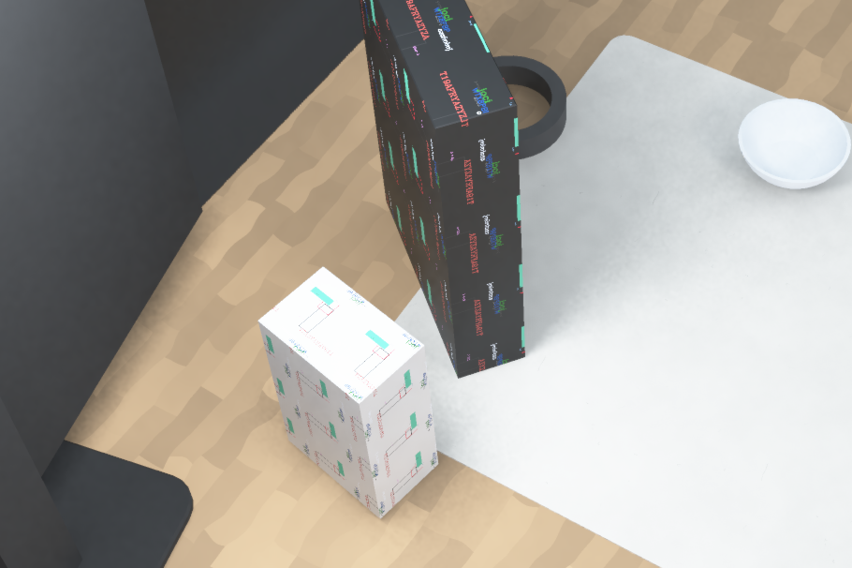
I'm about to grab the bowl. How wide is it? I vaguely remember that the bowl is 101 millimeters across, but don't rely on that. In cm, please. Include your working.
Depth: about 135.7 cm
Edge pixels: (739, 143), (850, 143)
Apparent size = 850 - 739 = 111 px
Focal length: about 1620 px
True size = depth * apparent size / focal length = 135.7 * 111 / 1620 = 9.3 cm
